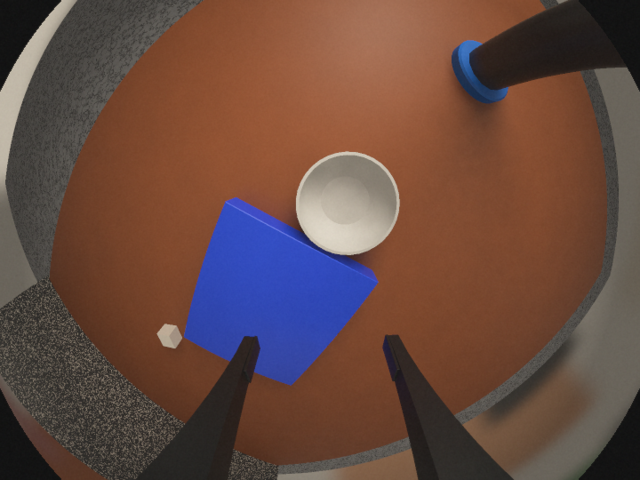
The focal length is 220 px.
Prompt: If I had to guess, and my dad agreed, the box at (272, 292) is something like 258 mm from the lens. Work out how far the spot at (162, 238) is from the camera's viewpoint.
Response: Roughly 244 mm from the viewpoint.

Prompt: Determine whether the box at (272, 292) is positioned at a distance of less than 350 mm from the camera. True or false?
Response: true

